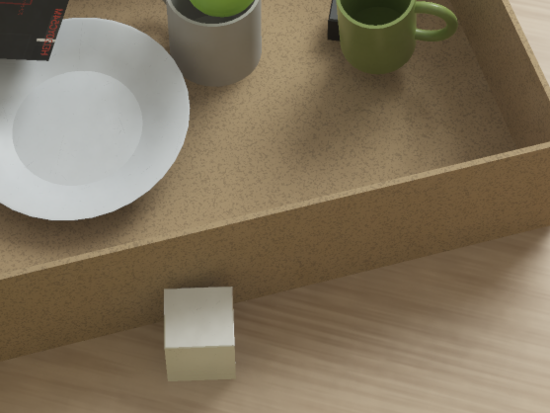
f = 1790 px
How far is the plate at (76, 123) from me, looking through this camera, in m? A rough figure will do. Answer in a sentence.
It's about 1.6 m away.
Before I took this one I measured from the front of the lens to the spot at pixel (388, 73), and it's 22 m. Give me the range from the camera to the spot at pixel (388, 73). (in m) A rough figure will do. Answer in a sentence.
22 m can't be right. It looks like about 1.6 m.
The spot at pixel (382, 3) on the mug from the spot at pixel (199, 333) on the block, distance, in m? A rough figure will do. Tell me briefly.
~0.4 m
